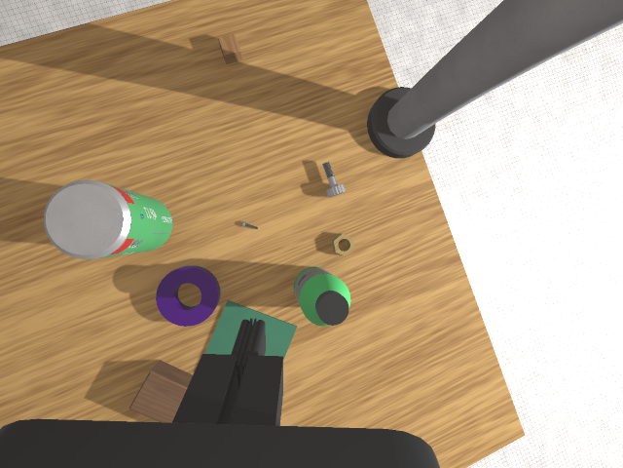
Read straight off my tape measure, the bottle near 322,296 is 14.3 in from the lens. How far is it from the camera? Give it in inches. 14.3 in
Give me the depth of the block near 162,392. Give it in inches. 17.3 in
